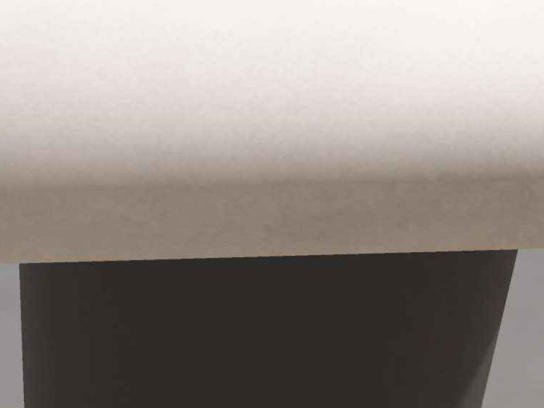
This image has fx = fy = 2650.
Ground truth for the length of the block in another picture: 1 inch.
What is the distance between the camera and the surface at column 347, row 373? About 15.1 inches.
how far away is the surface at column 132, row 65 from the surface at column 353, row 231 About 1.8 inches.
